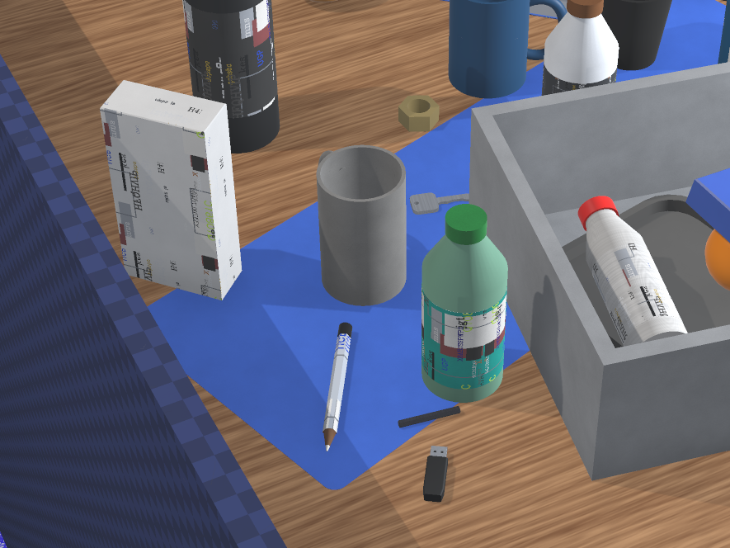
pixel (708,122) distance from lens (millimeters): 1455
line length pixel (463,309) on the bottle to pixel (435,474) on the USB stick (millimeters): 121
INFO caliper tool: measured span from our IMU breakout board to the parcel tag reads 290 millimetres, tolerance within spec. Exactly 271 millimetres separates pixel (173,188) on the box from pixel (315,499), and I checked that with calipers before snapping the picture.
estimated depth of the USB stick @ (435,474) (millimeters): 1256
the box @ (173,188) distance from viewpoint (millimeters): 1342
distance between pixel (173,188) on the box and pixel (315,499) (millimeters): 271
